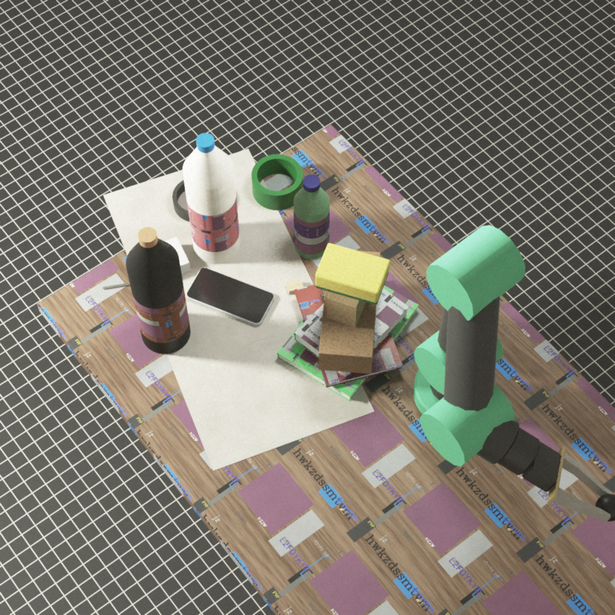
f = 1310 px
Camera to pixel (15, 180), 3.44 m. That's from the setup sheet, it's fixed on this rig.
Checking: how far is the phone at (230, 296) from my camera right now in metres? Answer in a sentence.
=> The distance from the camera to the phone at (230, 296) is 2.38 metres.
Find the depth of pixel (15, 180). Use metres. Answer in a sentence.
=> Pixel (15, 180) sits 3.44 metres from the camera.
